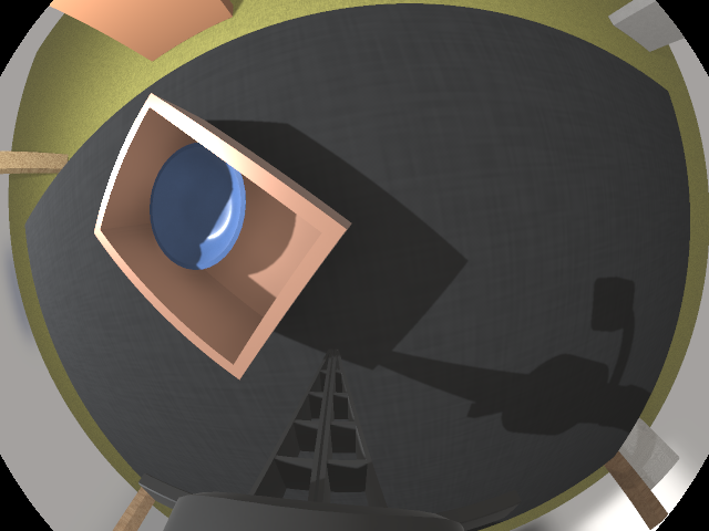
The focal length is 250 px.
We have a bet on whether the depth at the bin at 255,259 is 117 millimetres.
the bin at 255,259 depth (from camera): 152 millimetres
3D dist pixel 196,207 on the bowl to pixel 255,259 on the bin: 56 millimetres
